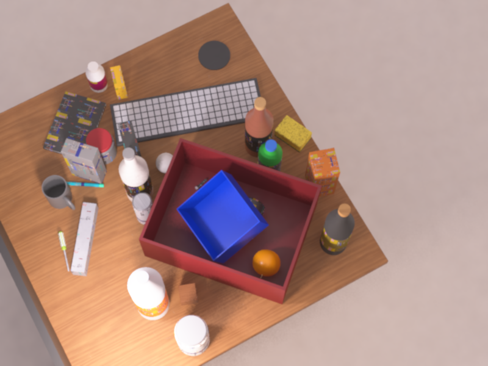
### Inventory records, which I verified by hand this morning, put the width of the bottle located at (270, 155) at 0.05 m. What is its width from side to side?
0.05 m

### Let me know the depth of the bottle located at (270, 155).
2.05 m

